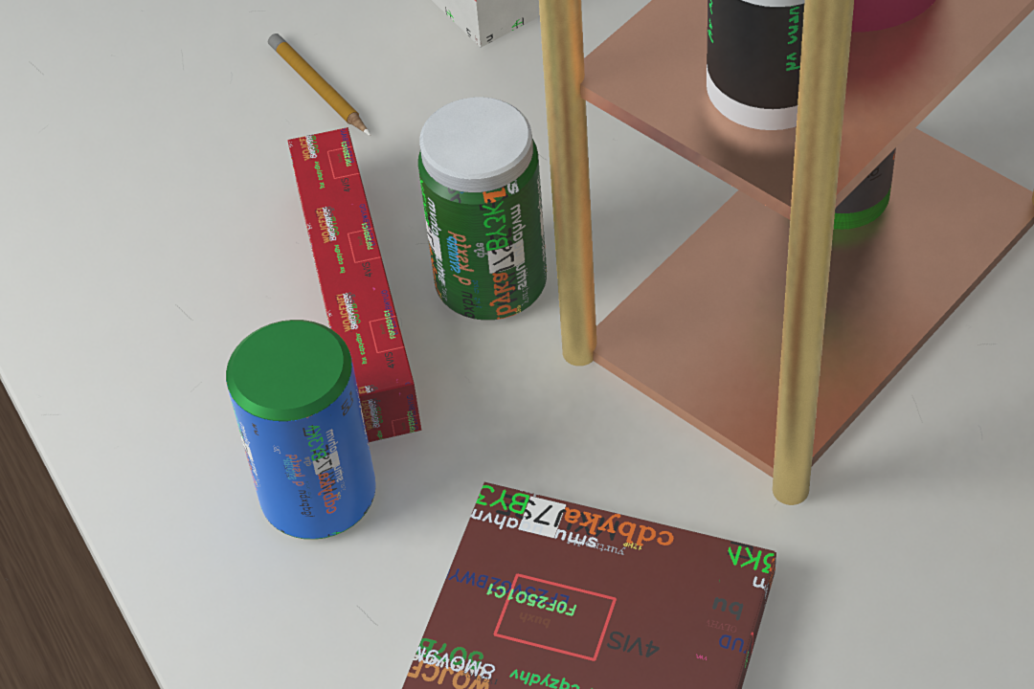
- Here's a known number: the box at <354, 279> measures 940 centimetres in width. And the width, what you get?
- That 940 centimetres doesn't fit this picture. I'd estimate 3.8 centimetres.
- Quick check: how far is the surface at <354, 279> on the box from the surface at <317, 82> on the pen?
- 20.8 centimetres
